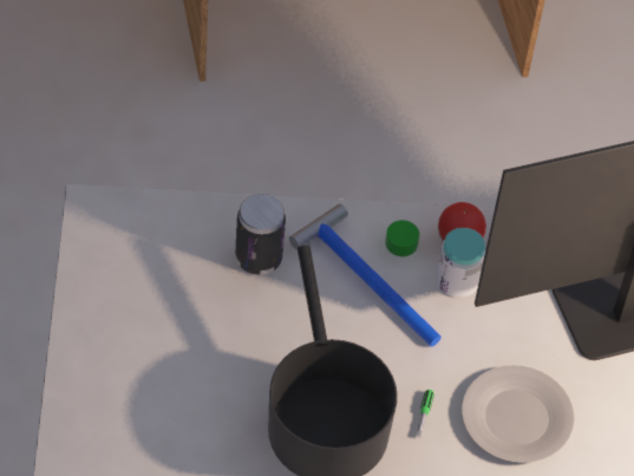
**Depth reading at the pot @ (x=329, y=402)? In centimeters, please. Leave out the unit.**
348

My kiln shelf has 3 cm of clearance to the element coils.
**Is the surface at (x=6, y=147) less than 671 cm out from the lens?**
Yes

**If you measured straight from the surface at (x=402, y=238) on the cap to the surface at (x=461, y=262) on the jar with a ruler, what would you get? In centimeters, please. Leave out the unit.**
15

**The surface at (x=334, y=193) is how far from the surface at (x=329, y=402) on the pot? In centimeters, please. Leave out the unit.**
123

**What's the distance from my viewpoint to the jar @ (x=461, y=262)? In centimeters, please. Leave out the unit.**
354

